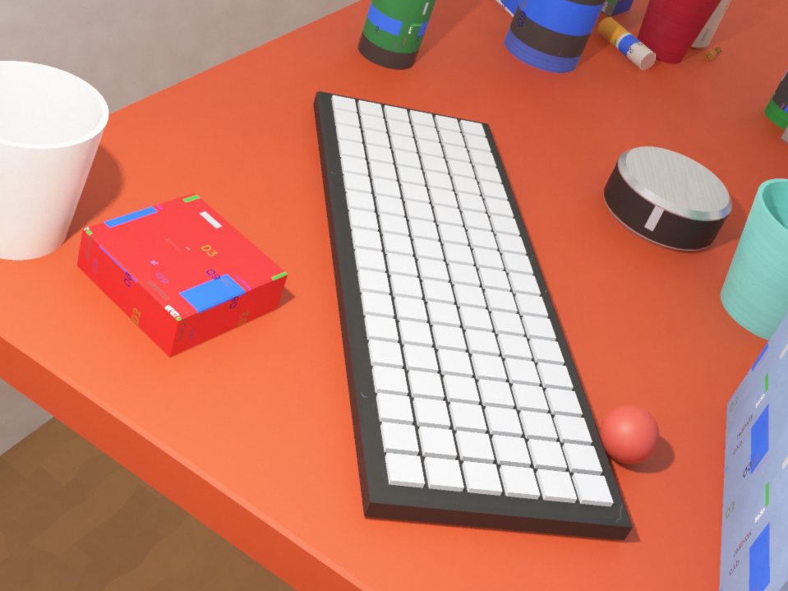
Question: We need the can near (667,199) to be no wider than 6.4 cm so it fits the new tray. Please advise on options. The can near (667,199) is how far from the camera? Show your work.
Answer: Actual size: about 8.3 cm
Edges: (612, 172), (722, 226)
Apparent size = sqrt((722 - 612)^2 + (226 - 172)^2) = 123 px
Focal length: about 1090 px
Distance = focal length * actual size / apparent size = 1090 * 8.3 / 123 = 73.6 cm
